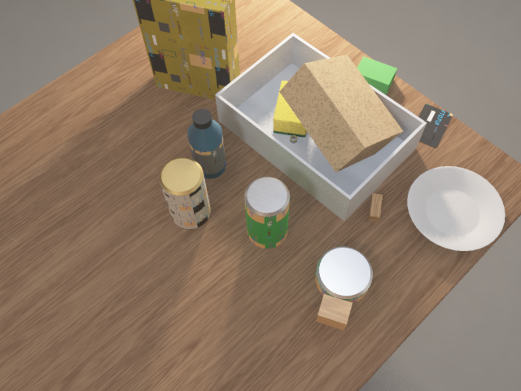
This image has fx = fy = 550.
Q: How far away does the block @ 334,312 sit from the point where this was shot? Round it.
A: Approximately 32 inches.
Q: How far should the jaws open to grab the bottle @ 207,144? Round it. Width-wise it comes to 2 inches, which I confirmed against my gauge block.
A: The stated value is 2 inches.
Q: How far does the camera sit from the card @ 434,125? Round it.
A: The camera is 37 inches from the card @ 434,125.
